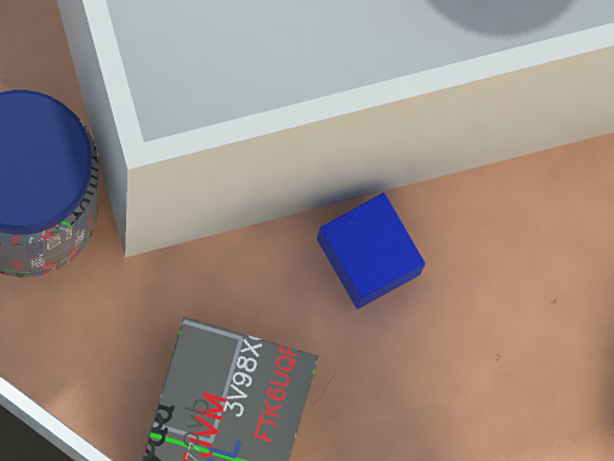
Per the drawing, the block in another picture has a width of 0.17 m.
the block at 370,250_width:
0.04 m
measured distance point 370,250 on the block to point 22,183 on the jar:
0.19 m
